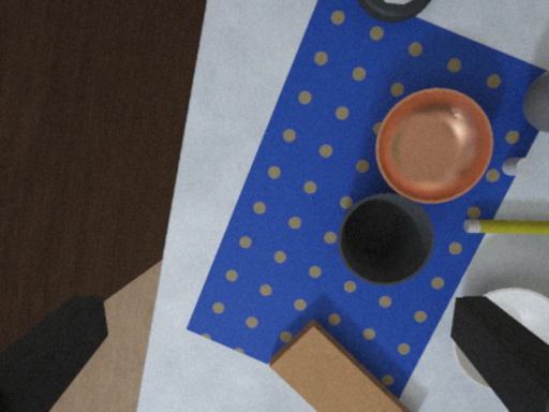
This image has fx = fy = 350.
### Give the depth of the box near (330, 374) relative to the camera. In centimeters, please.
41.5 centimeters

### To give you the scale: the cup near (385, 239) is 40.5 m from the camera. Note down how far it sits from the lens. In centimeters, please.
40.5 m can't be right. It looks like about 40.5 centimeters.

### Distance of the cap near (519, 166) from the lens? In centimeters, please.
36.4 centimeters

